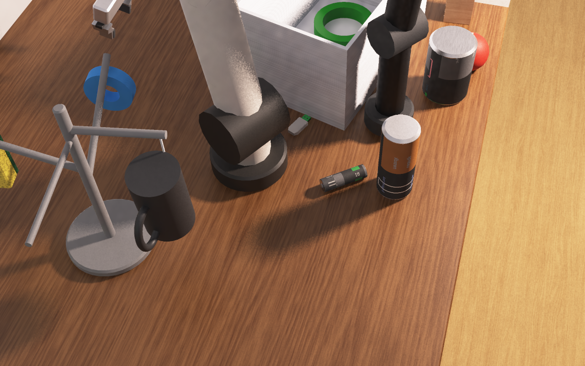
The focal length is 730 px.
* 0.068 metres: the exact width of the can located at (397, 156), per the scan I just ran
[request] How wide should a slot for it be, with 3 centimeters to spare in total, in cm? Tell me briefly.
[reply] It works out to 9.8 centimeters.
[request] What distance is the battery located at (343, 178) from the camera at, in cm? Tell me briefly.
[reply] The depth is 145.4 centimeters.
